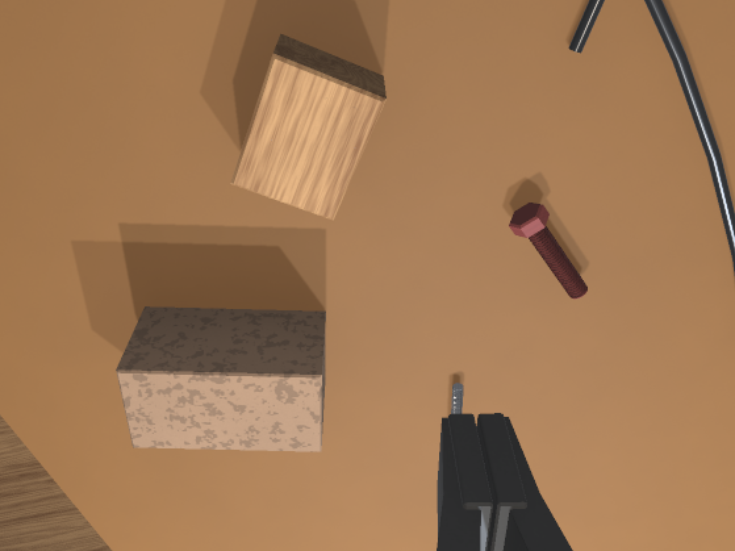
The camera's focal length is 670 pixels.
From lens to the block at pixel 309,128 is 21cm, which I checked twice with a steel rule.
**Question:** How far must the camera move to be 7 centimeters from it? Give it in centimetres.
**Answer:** 14

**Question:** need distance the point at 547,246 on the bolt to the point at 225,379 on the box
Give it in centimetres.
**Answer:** 13.1

